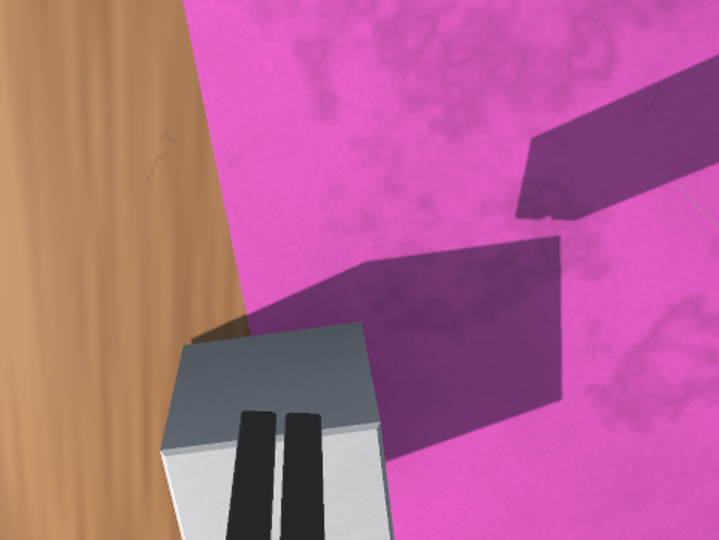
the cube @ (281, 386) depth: 11.8cm.
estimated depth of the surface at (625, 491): 15.4cm.
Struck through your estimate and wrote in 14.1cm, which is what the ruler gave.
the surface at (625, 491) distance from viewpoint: 14.1cm.
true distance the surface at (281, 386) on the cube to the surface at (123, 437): 3.6cm.
